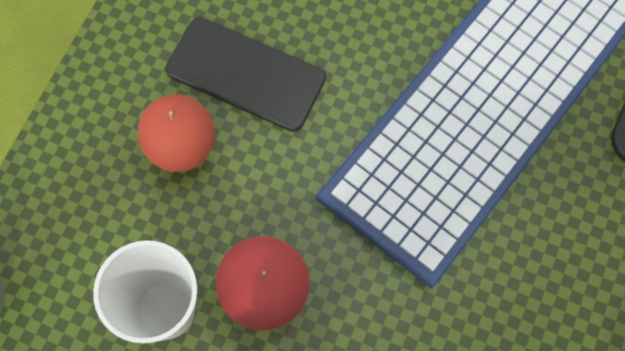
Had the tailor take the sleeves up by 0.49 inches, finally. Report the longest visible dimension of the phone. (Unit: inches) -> 5.6
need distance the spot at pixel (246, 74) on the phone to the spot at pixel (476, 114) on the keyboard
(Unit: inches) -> 8.6
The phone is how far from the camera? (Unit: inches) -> 22.3
